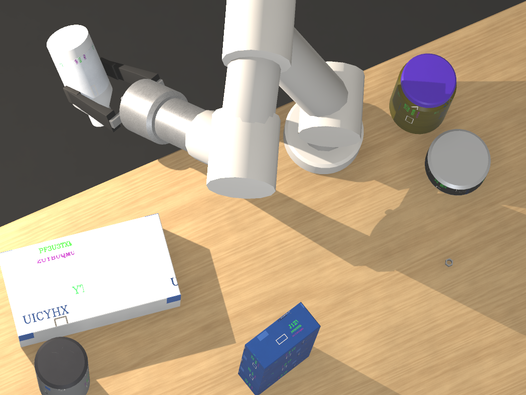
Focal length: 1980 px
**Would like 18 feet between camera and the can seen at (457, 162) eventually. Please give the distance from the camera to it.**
8.6 feet

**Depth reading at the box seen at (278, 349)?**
7.9 feet

